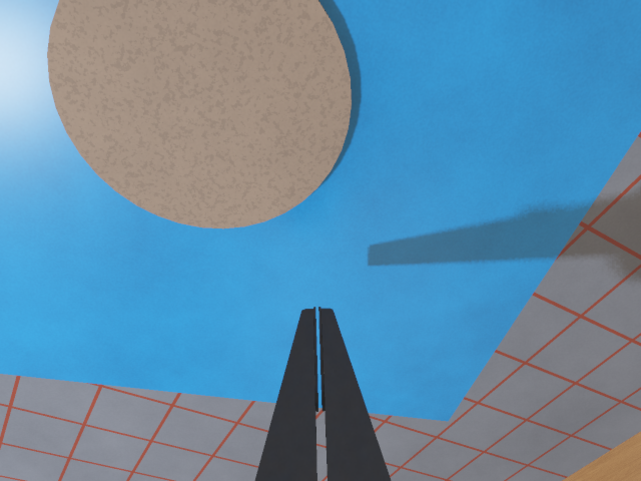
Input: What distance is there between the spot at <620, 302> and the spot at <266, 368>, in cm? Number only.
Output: 15.7
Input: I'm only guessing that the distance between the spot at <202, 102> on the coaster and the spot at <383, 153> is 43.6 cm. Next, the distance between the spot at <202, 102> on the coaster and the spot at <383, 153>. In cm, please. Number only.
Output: 5.8
